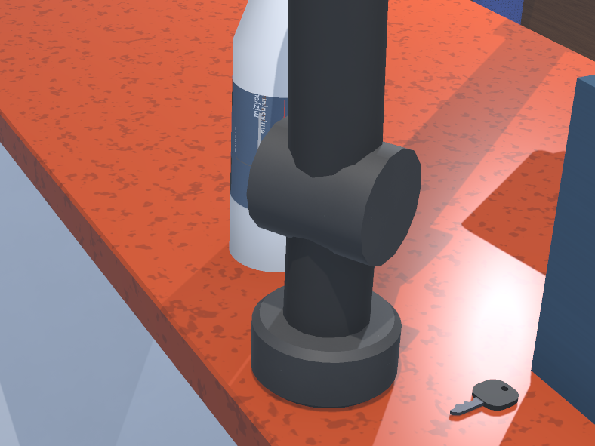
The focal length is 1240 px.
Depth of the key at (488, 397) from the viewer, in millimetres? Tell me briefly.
It's roughly 648 millimetres from the lens.
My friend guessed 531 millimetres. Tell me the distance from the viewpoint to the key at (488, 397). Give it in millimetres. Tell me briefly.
I'd say 648 millimetres.
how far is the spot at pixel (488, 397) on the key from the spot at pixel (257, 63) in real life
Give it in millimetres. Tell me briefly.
Roughly 224 millimetres.
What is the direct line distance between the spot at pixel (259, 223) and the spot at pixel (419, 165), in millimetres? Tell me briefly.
approx 85 millimetres
